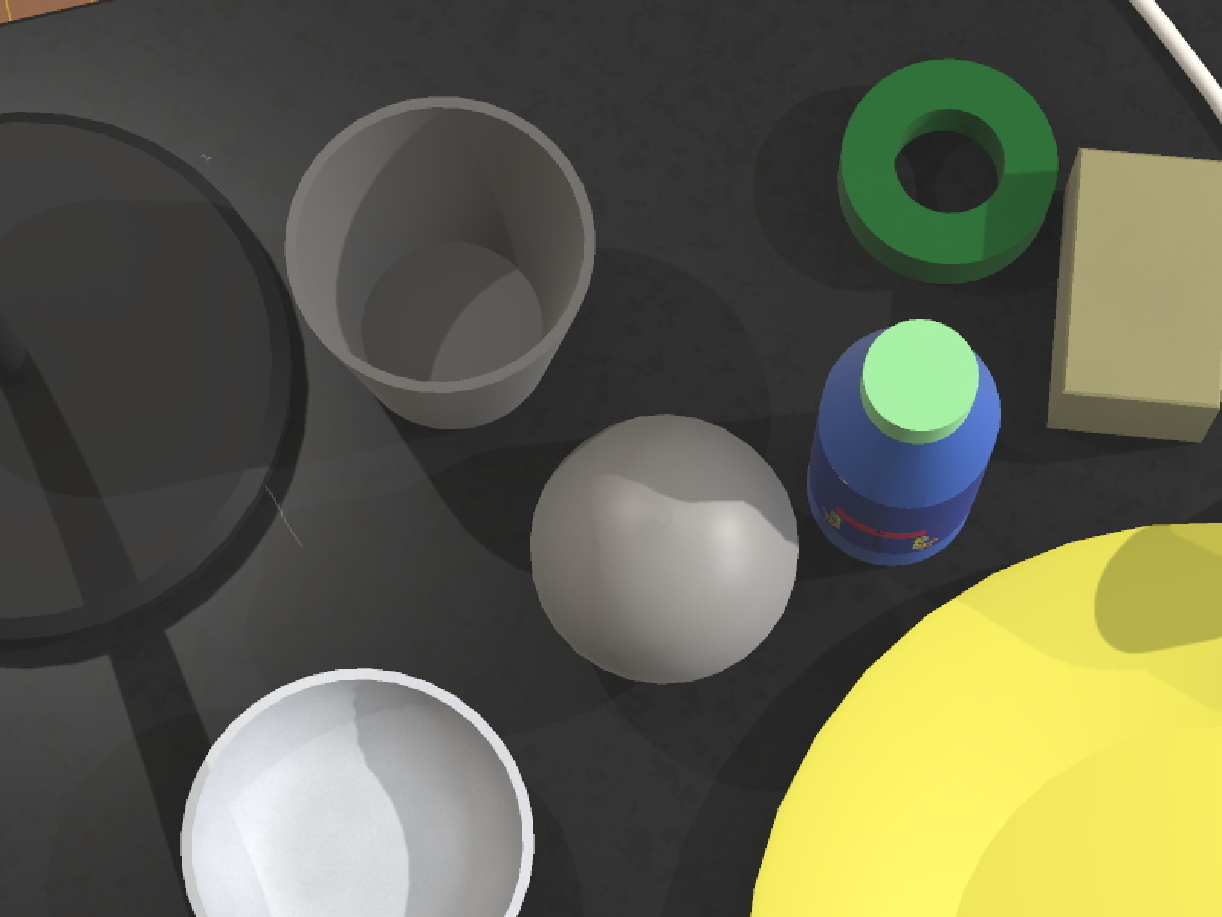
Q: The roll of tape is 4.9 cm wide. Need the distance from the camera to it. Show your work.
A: Physical size = 4.9 cm, as given
Edges: (843, 137), (1048, 205)
Apparent size = √((1048 − 843)² + (205 − 137)²) = 216 px
Focal length ≈ 3840 px
Depth = focal length × physical size / apparent size = 3840 × 4.9 / 216 = 87.1 cm
